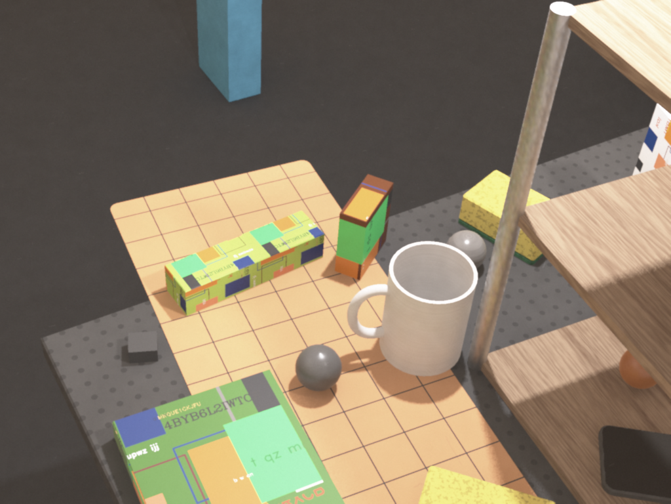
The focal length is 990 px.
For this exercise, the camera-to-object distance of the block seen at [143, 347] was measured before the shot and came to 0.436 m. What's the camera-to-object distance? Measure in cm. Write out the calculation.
Depth = 43.6 cm (given)
There's nothing to calculate: the depth is 43.6 cm.
